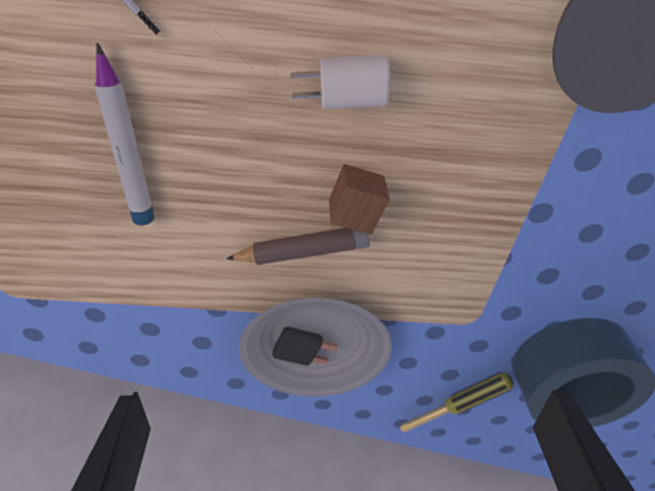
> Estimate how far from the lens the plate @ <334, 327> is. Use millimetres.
449
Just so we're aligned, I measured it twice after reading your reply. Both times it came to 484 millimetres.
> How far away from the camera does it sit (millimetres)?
484
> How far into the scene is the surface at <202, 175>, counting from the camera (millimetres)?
376
